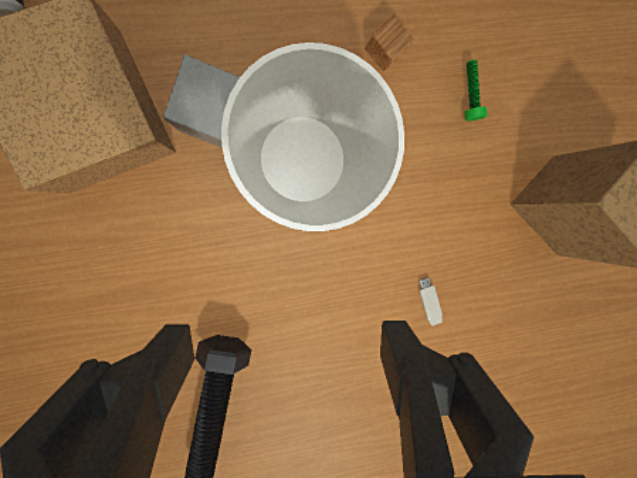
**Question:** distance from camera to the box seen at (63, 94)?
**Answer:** 18.6 cm

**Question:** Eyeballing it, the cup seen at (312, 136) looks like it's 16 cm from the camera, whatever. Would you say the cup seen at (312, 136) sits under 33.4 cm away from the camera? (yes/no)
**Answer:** yes

